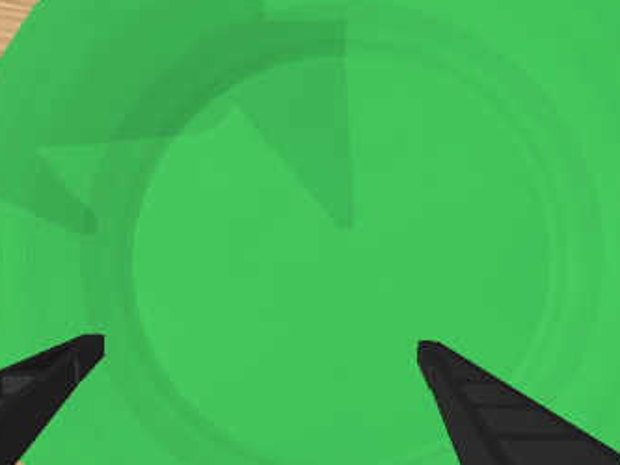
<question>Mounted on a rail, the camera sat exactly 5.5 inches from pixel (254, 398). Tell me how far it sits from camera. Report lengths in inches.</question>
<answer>5.5 inches</answer>
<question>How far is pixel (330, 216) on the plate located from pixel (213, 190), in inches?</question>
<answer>~1 inch</answer>
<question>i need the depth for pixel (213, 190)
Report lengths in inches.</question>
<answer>~5.2 inches</answer>
